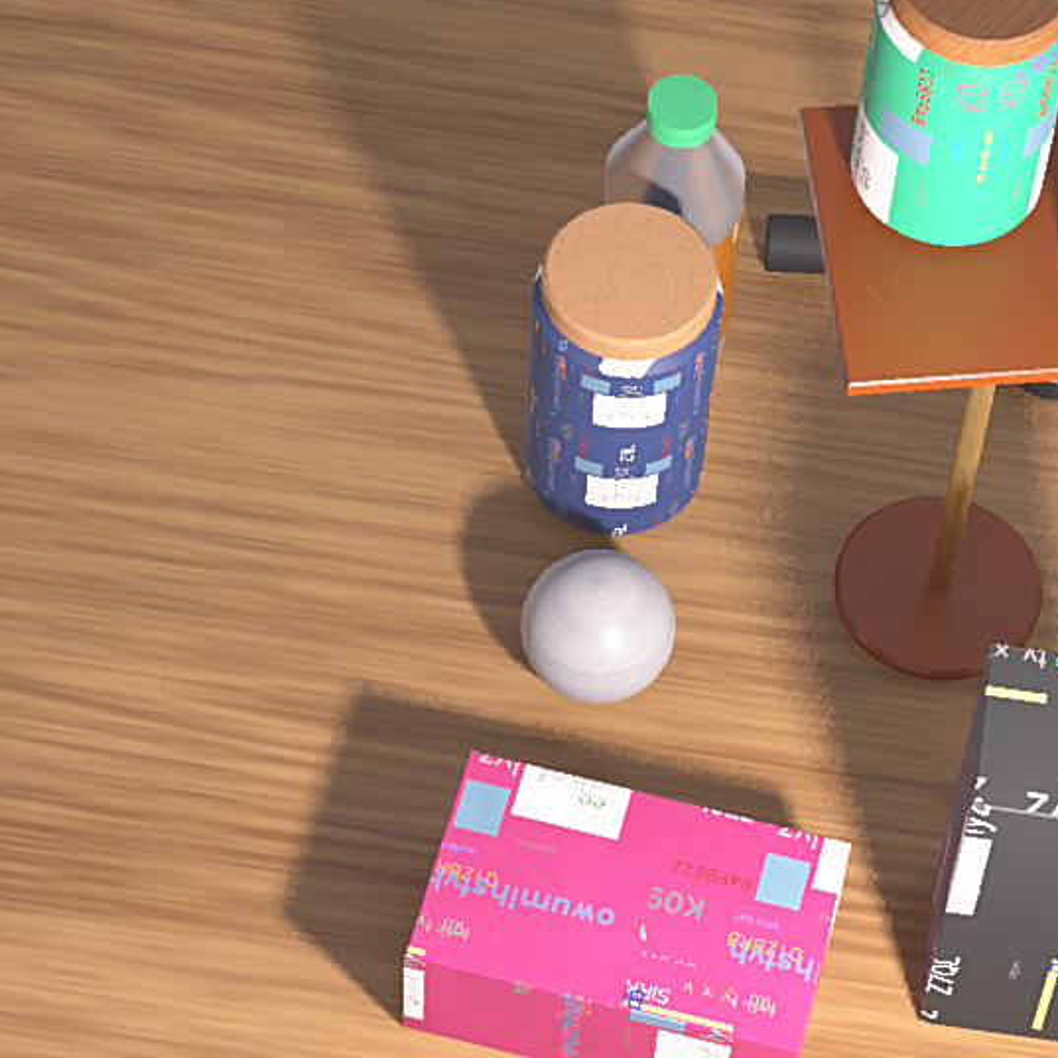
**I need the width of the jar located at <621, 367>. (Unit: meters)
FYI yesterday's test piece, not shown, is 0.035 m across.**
0.08 m

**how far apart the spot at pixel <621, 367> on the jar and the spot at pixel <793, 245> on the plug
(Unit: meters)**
0.2 m

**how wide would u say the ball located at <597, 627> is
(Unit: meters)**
0.06 m

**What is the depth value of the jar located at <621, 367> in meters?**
1.83 m

